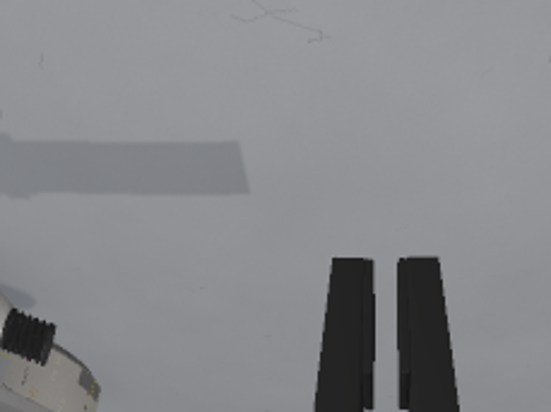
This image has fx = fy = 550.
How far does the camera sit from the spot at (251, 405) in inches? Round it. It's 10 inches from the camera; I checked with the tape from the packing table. 10
